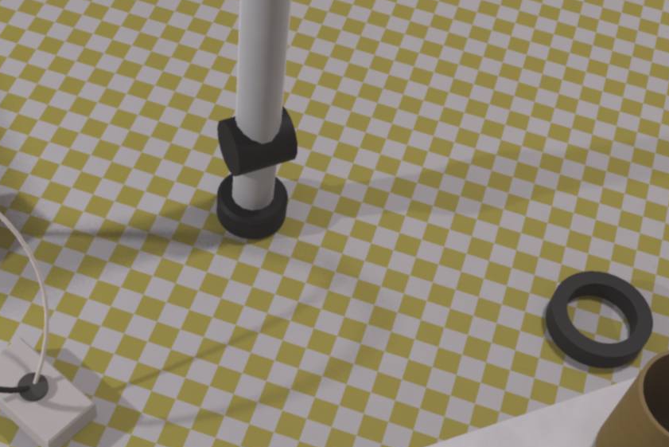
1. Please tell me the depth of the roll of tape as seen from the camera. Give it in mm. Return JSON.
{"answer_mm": 1174}
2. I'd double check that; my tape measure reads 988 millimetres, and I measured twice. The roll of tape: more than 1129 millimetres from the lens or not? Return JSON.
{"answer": false}
